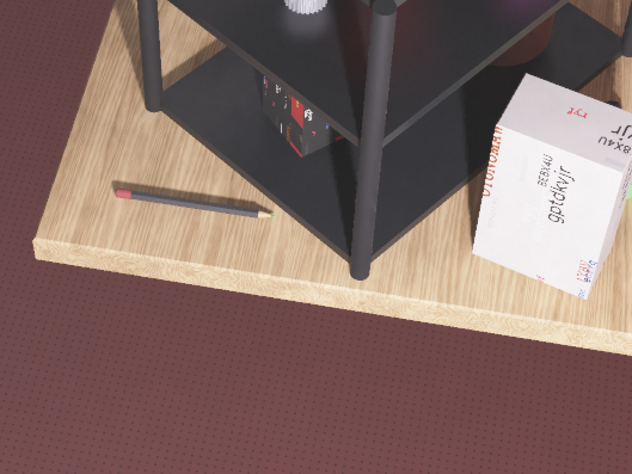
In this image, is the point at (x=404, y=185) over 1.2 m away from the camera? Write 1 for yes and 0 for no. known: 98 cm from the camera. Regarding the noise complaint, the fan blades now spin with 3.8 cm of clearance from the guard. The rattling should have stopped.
0
